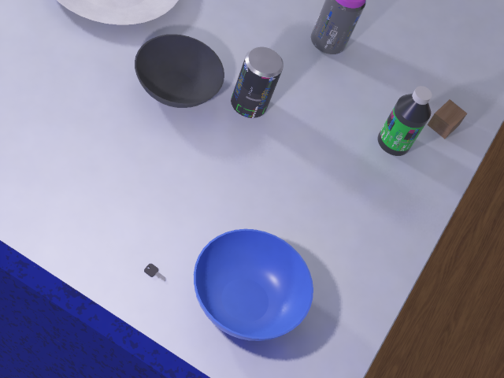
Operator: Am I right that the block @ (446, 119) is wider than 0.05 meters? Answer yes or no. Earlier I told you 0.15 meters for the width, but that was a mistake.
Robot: yes
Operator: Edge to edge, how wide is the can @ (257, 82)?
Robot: 0.06 meters
